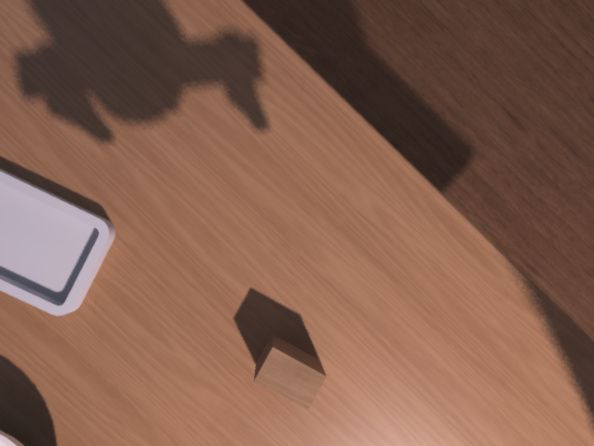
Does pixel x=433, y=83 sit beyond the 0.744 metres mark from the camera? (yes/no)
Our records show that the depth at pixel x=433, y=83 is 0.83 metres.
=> Yes
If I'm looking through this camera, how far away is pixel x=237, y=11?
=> That's 0.237 metres.
